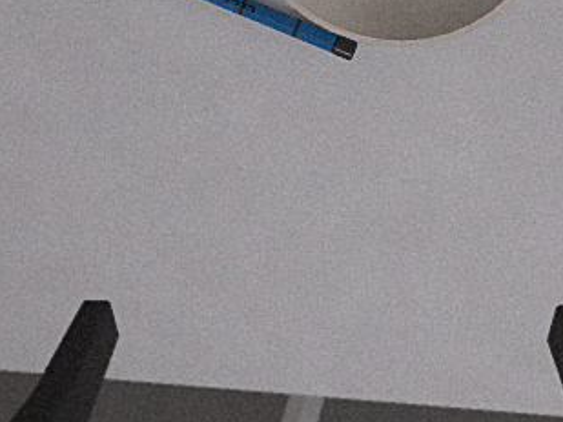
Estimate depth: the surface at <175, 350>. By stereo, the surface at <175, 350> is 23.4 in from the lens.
23.4 in

